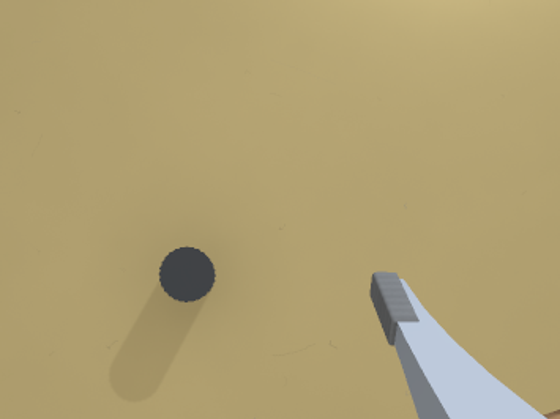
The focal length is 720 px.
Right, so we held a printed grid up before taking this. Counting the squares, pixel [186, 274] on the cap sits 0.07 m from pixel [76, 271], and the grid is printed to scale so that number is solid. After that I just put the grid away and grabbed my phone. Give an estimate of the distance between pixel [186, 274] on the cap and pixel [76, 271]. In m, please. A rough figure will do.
It's 0.07 m.
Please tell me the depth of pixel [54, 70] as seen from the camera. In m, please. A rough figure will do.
0.37 m.
